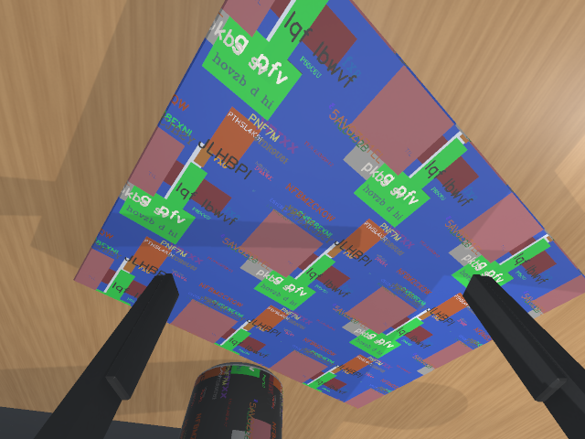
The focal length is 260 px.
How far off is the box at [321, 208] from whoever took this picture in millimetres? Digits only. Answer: 107
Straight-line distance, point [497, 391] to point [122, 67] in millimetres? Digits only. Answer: 353
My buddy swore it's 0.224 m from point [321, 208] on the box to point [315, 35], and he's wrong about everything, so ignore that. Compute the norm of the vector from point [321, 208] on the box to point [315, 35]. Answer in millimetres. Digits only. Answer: 58
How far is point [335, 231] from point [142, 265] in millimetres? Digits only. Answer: 91
